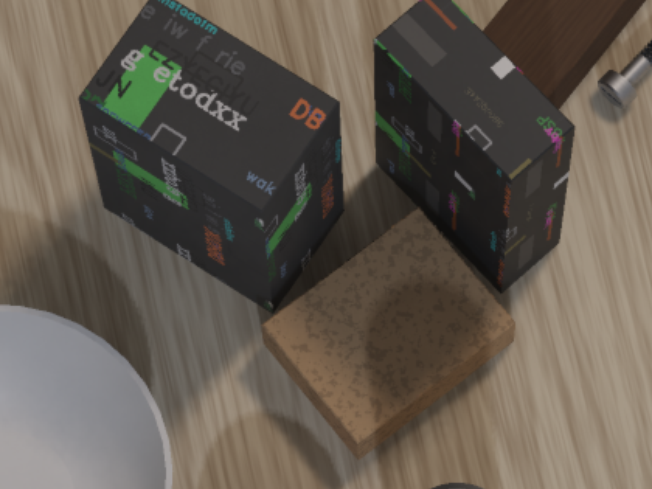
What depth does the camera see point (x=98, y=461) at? 1.85 meters
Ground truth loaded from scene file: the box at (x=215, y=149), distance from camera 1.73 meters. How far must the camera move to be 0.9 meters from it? 0.83 meters
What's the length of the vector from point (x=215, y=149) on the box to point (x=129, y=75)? 0.05 meters
